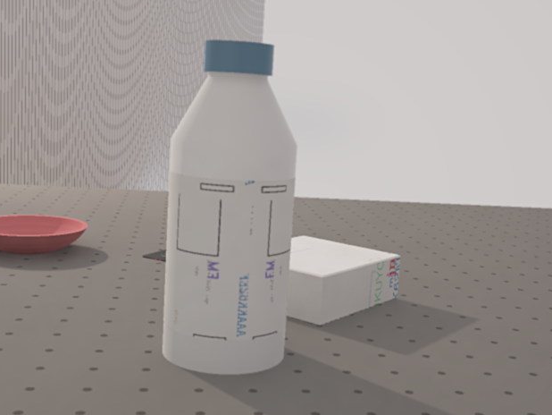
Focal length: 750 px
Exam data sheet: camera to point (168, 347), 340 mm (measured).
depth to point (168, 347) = 340 mm
